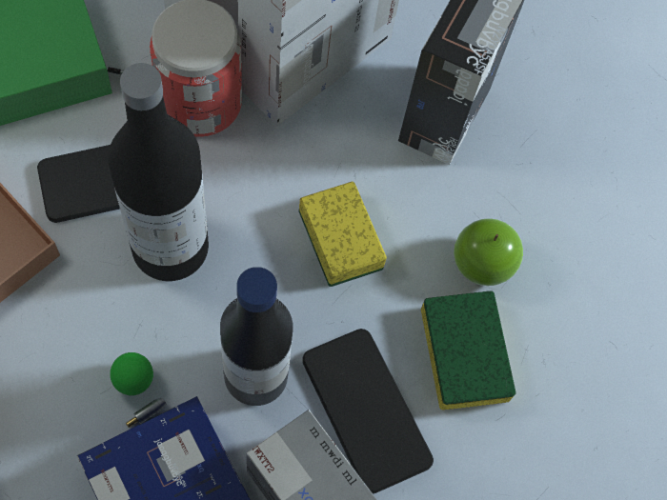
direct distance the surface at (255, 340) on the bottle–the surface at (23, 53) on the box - 16.9 inches
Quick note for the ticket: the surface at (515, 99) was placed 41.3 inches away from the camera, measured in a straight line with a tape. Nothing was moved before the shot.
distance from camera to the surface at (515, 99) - 41.3 inches
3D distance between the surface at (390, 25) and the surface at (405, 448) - 15.8 inches
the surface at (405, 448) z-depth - 35.5 inches
